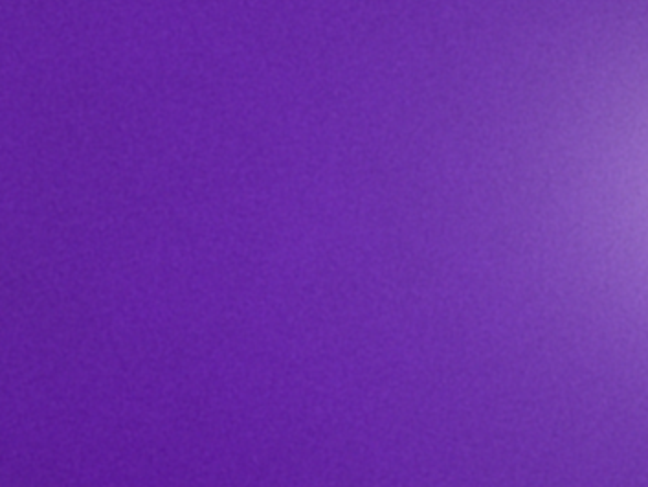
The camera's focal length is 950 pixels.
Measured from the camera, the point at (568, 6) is 150 millimeters away.
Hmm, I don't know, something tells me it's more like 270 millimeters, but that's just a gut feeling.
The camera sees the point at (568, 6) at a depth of 150 millimeters.
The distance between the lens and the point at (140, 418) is 146 millimeters.
